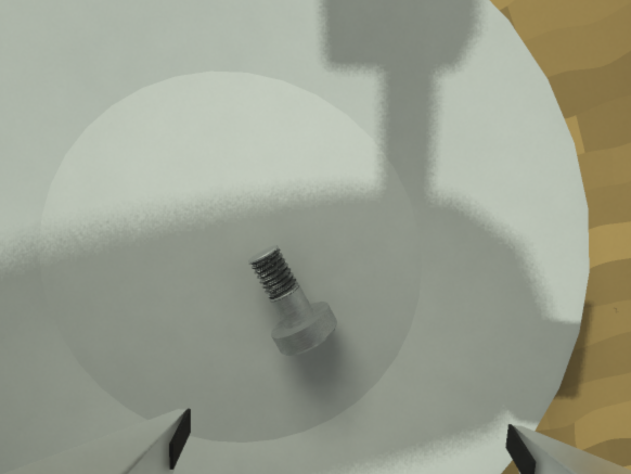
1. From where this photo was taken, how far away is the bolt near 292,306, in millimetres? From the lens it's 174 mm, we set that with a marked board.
174 mm.
